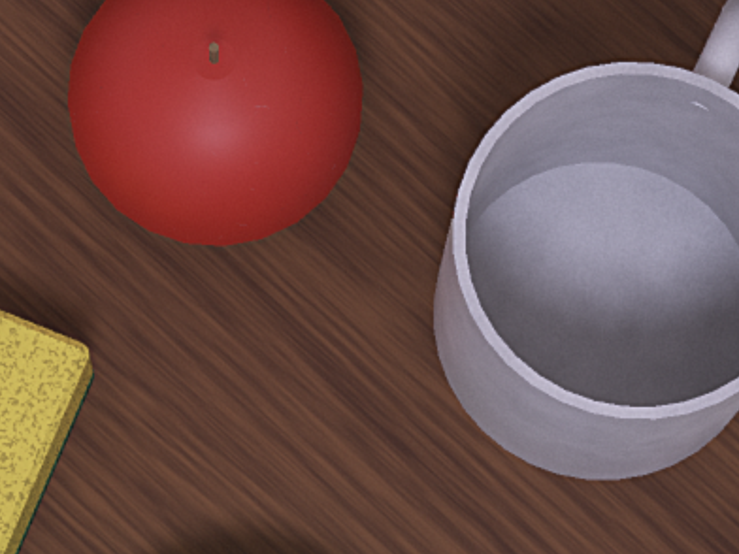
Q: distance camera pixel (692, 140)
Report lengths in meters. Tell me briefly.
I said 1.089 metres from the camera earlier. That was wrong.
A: Around 0.863 metres.
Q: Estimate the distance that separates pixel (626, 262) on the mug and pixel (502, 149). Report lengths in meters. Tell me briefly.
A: Somewhere around 0.075 metres.
